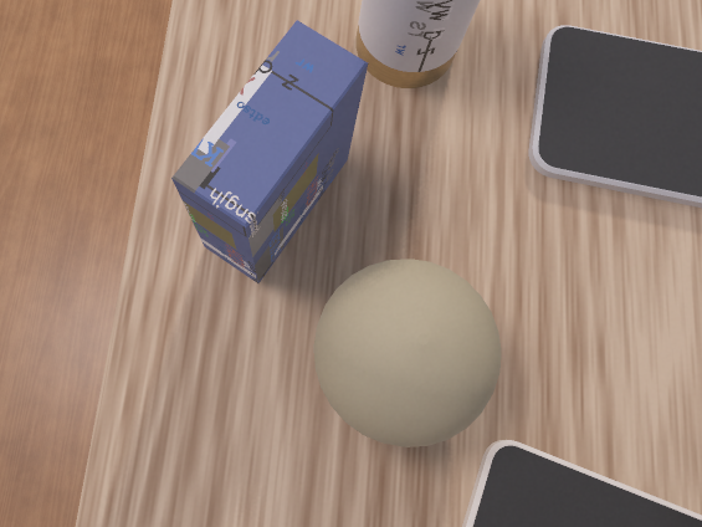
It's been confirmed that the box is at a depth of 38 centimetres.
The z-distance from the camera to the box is 38 centimetres.
